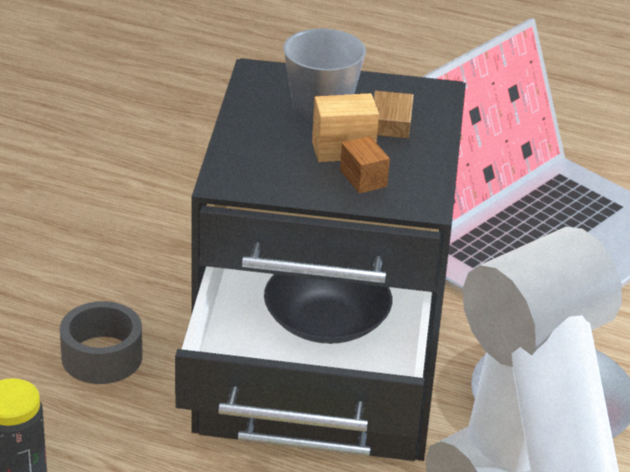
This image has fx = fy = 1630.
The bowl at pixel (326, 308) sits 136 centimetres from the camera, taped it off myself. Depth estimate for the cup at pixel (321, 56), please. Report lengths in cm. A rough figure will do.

139 centimetres

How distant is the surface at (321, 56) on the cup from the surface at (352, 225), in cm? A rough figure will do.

19 centimetres

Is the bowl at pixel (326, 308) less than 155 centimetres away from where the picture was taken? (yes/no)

yes

